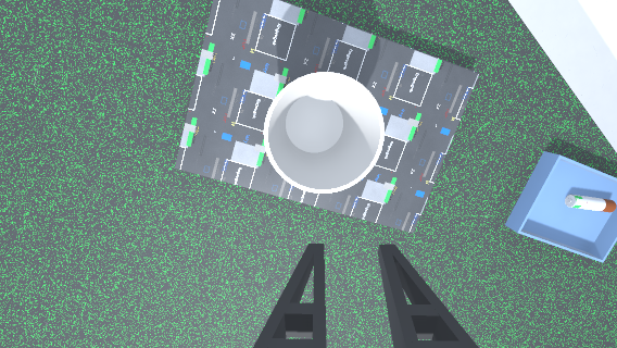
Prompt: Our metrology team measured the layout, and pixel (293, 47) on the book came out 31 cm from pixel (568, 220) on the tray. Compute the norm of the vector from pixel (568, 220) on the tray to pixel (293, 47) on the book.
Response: Straight line: 31 cm.

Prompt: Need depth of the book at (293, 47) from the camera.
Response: That's 25.2 cm.

